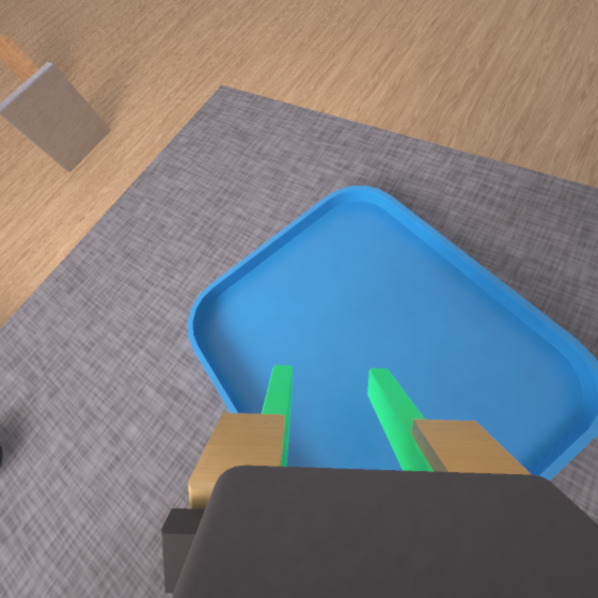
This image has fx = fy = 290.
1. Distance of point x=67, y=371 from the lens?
11.7 in
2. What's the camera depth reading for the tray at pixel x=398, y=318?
10 in
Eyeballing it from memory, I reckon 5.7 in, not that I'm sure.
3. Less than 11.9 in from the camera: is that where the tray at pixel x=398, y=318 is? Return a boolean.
true
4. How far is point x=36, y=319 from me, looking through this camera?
13 in
